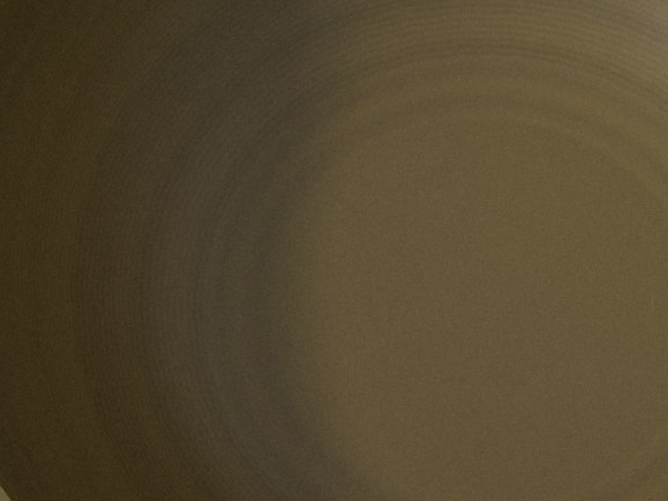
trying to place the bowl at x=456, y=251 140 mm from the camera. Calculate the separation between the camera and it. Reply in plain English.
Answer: Its depth is about 294 mm.
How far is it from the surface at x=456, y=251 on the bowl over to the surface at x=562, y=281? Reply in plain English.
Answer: Just about 18 mm.
